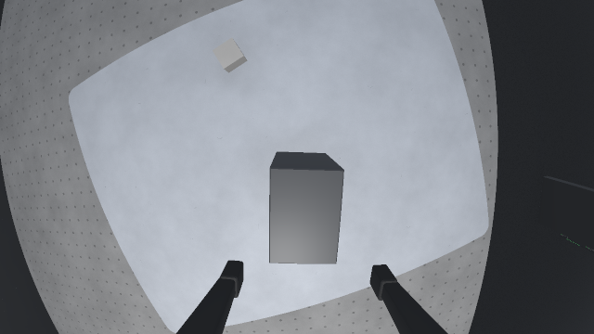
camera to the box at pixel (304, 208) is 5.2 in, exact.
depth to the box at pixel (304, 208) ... 5.2 in
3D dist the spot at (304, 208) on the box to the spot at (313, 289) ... 4.7 in
